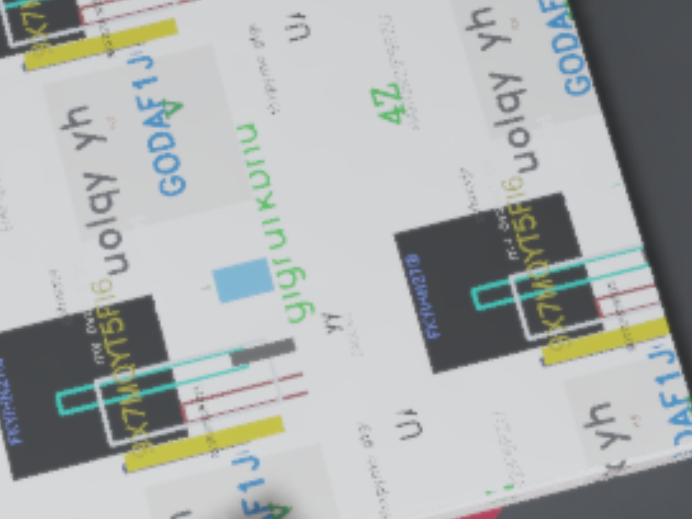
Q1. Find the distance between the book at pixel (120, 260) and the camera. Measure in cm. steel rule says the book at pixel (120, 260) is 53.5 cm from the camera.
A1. 53.5 cm

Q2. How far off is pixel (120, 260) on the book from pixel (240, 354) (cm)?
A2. 3.4 cm

